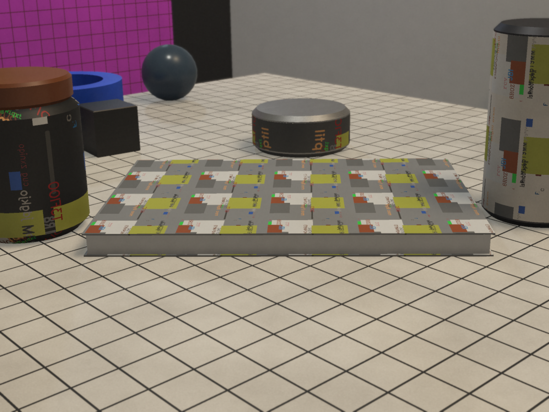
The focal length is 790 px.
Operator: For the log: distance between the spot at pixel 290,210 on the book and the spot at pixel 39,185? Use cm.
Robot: about 15.1 cm
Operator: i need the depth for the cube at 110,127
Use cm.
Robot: about 66.8 cm
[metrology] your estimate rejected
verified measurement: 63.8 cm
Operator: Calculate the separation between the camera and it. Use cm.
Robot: 63.8 cm
